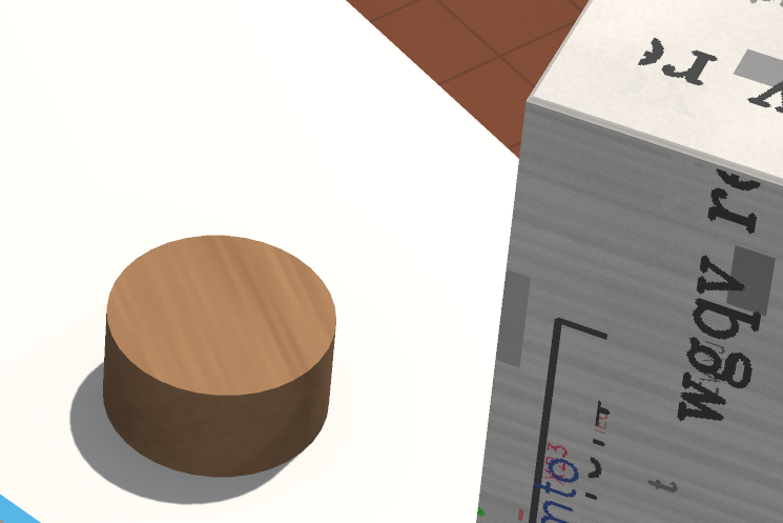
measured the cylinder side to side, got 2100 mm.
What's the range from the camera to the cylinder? 1021 mm
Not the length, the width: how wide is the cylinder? It looks closer to 42 mm, so I'd double-check that 2100 mm.
